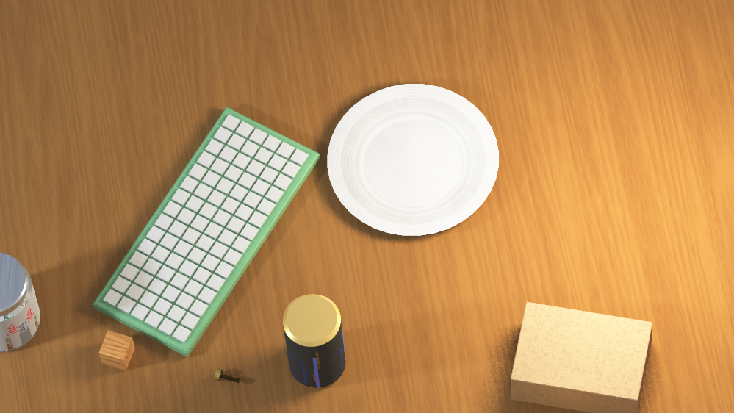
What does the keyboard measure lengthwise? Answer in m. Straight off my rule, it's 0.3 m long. 0.3 m.
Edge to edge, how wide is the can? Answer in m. 0.06 m.
